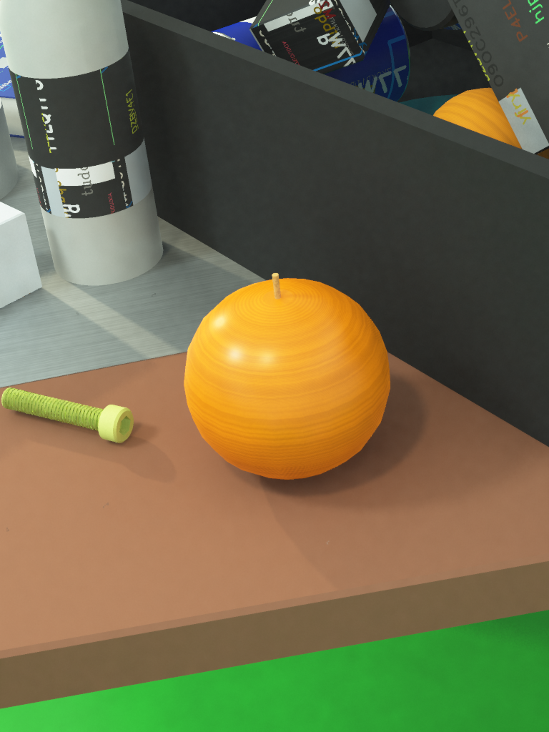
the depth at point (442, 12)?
Roughly 63.8 centimeters.

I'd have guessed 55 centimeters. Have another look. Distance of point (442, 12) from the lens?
Roughly 63.8 centimeters.

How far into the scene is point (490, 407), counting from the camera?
Roughly 53.2 centimeters.

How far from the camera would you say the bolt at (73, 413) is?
Roughly 54.6 centimeters.

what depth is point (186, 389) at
Roughly 49.5 centimeters.

